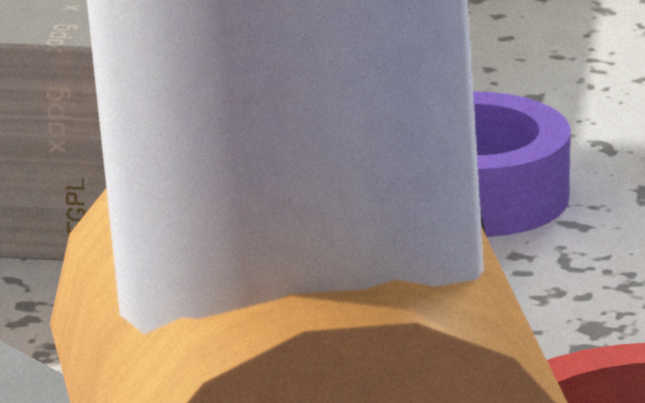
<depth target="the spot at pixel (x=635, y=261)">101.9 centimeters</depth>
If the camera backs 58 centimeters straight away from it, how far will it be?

159.9 centimeters

